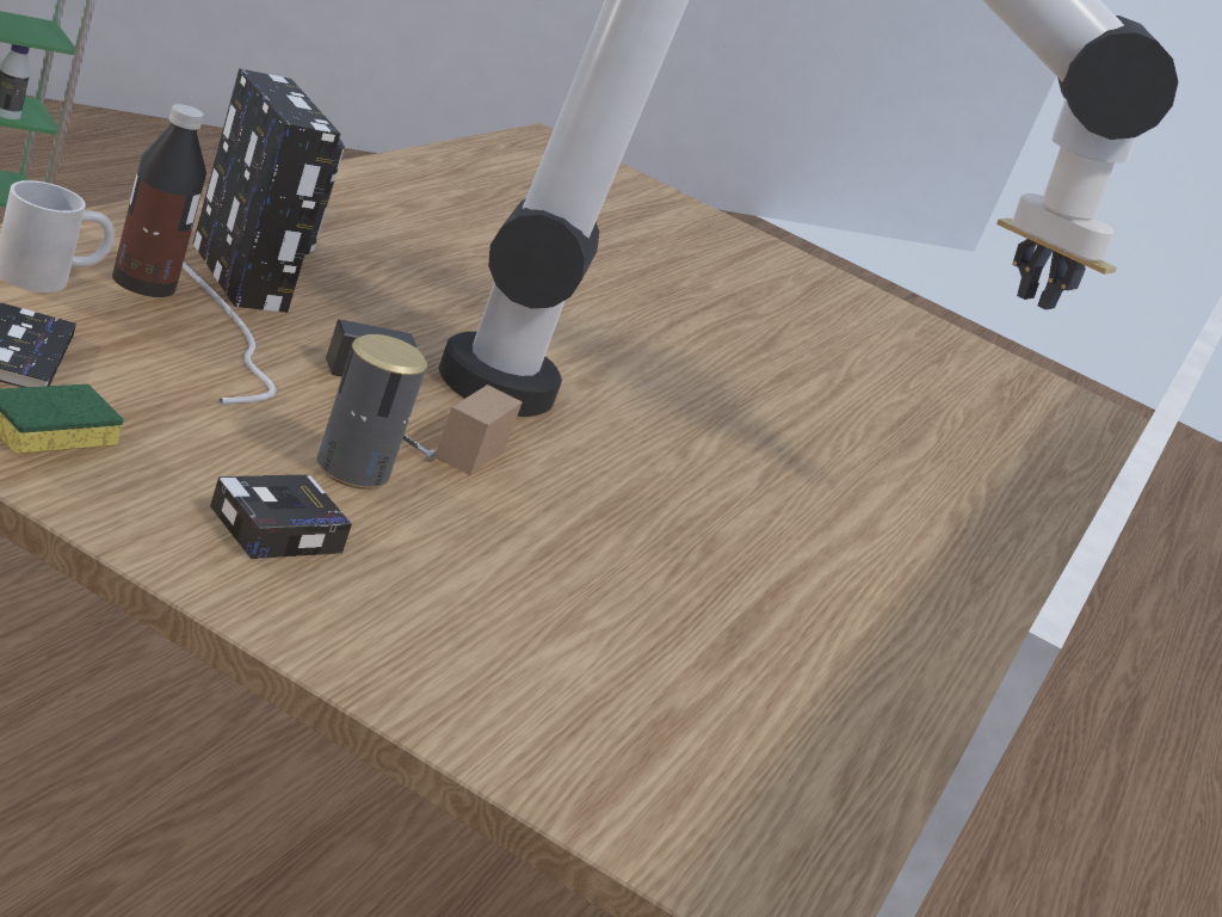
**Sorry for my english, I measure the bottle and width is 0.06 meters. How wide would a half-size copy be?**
It works out to 0.03 meters.

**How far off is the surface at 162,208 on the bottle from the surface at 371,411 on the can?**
The Euclidean distance from the surface at 371,411 on the can to the surface at 162,208 on the bottle measures 0.35 meters.

